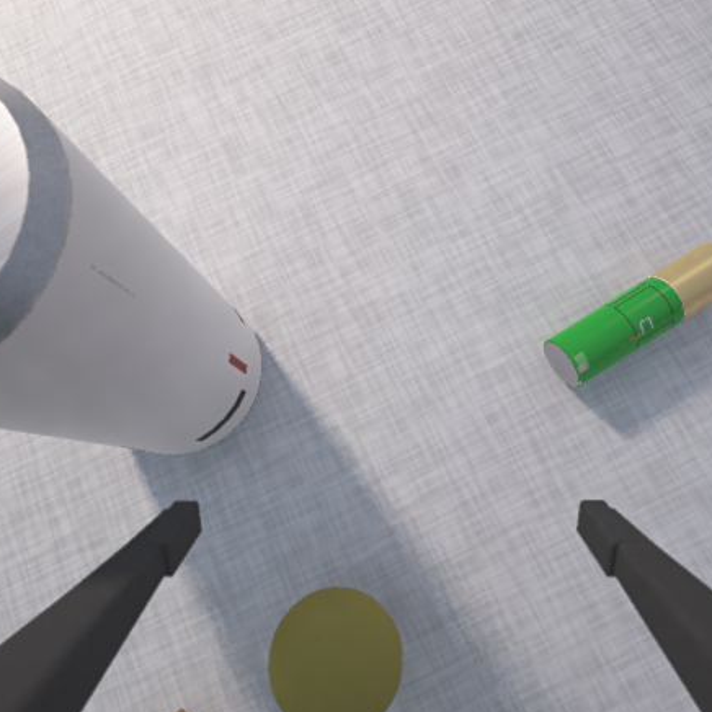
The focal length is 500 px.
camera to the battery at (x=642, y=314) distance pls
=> 17.2 cm, roughly.
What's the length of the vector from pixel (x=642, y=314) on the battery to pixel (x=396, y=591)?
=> 13.3 cm or so.
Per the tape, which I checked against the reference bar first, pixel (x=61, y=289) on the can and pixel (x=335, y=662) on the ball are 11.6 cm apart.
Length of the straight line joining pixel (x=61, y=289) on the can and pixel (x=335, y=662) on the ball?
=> It comes to 11.6 cm.
